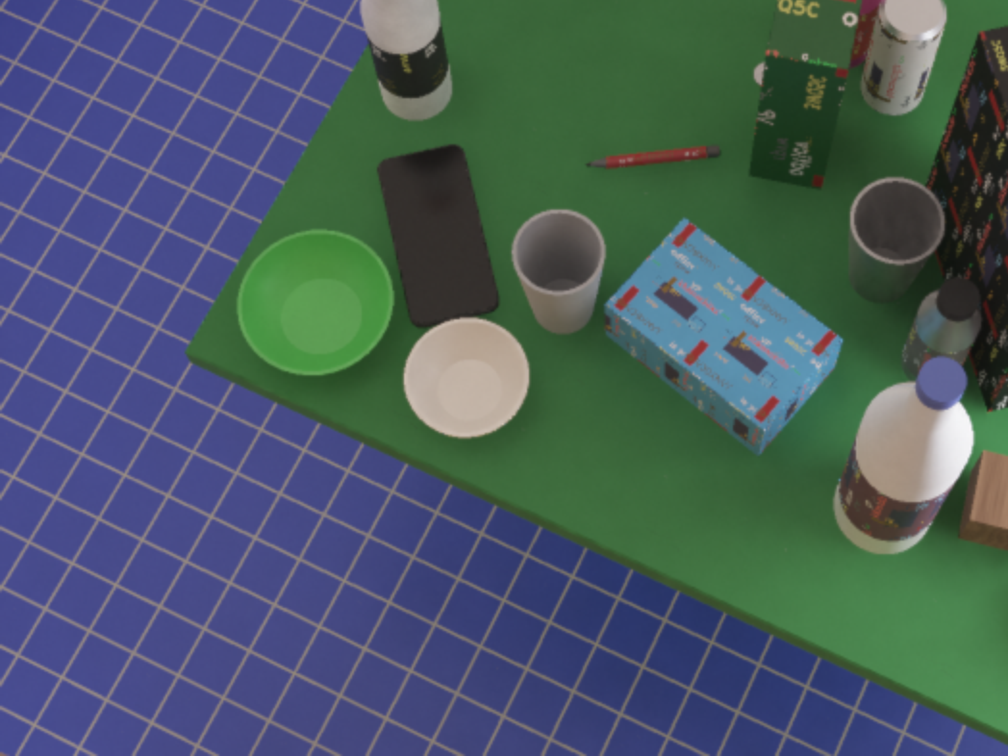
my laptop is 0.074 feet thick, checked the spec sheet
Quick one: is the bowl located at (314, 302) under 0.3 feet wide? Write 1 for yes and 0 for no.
0
